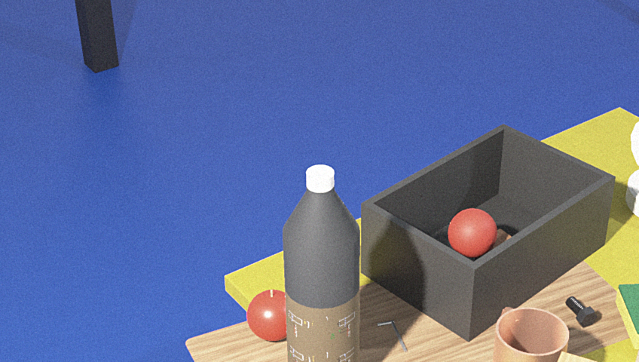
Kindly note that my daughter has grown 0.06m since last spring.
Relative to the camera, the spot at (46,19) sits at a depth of 3.87m.
